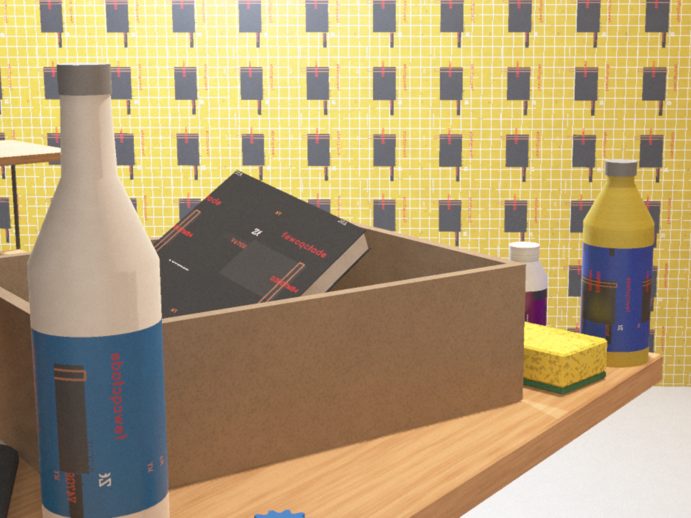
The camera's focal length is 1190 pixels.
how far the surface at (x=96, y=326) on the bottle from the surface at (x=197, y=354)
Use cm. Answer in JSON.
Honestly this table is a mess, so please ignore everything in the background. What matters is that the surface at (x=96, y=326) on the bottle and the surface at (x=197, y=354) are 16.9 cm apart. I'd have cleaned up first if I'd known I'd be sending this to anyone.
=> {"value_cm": 16.9}
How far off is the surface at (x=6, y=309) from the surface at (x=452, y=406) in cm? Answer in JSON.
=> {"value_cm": 36.3}
